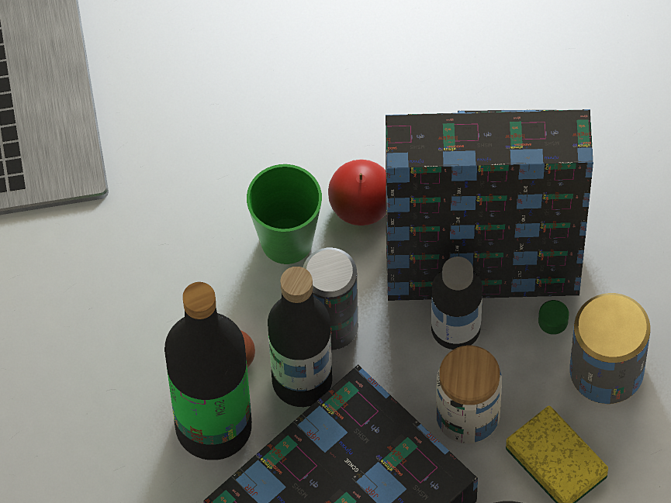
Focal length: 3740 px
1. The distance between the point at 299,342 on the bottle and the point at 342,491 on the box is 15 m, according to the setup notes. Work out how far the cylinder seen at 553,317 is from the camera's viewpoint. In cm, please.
372 centimeters.
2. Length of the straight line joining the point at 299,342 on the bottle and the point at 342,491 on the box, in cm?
That 15 m doesn't fit this picture. I'd estimate 15 centimeters.
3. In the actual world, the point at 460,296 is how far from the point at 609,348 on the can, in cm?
15 centimeters.
